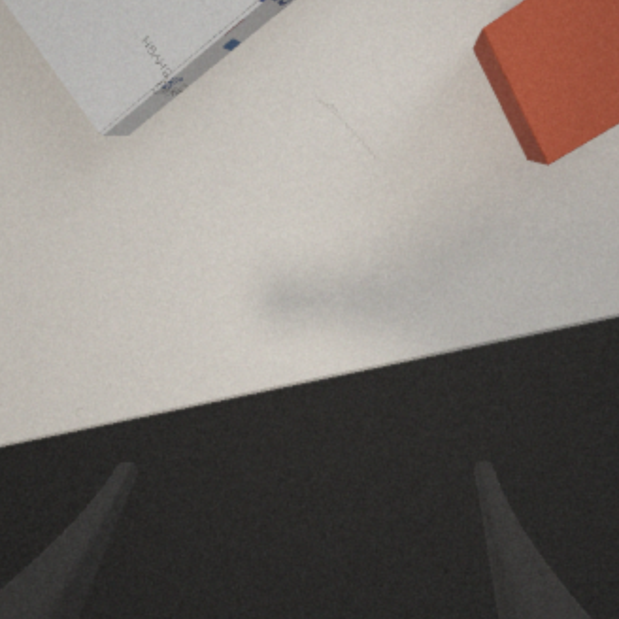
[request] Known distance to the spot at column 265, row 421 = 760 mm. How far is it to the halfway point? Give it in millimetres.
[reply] 380 mm.
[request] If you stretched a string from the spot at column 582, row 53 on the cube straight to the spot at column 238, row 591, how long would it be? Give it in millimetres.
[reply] 889 mm.
